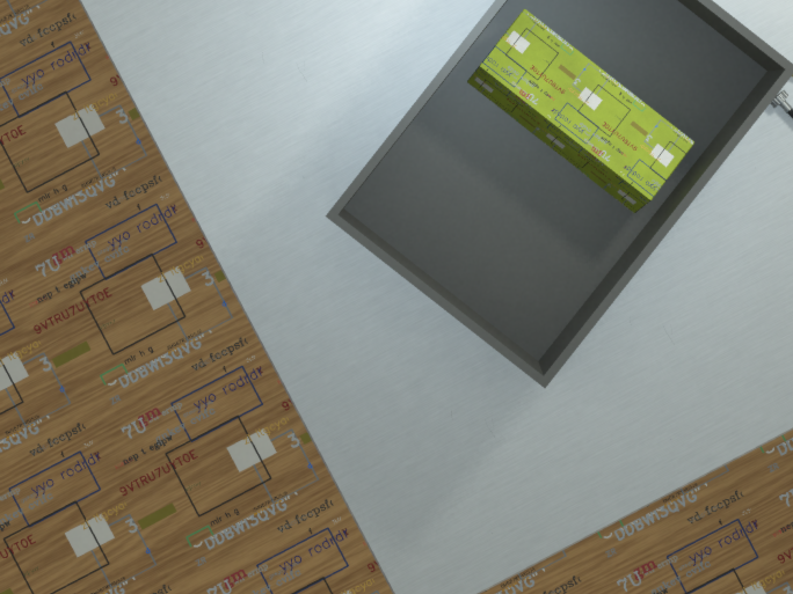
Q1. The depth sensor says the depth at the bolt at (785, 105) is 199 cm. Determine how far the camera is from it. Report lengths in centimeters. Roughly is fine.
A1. 199 cm, as you mentioned.

